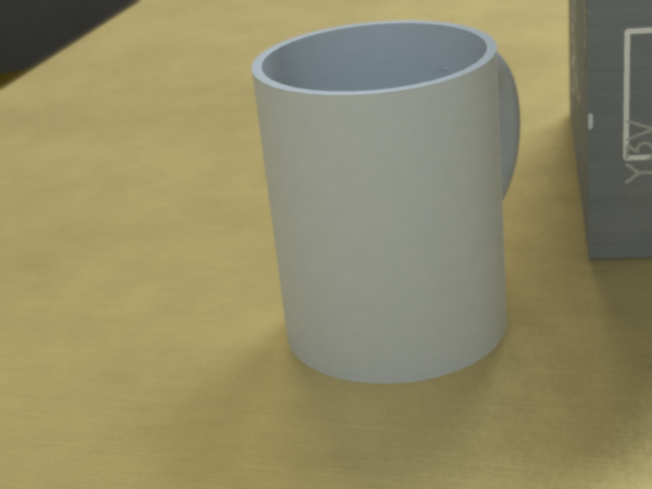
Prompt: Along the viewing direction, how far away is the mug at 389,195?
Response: 13.5 inches

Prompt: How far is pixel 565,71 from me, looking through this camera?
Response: 25 inches

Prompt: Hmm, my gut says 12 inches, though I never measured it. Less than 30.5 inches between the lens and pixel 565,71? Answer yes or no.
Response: yes

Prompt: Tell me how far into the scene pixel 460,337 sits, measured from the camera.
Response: 14.6 inches

